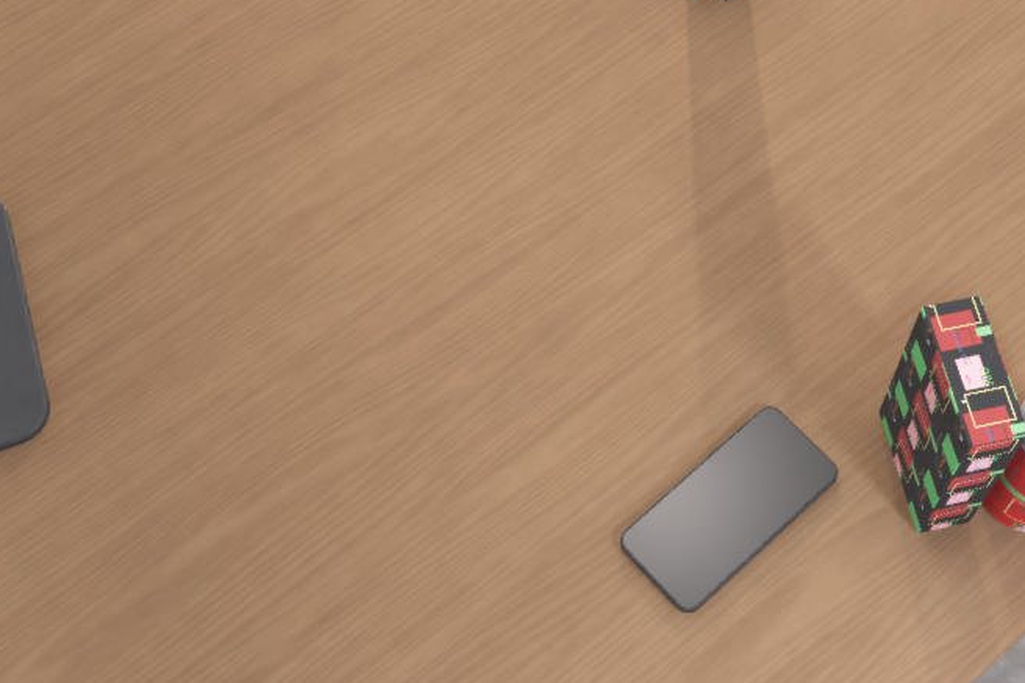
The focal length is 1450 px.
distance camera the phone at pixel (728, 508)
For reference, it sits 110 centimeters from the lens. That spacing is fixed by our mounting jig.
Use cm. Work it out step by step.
Distance from the camera ≈ 110.0 cm, as given
So the depth is 110.0 cm.
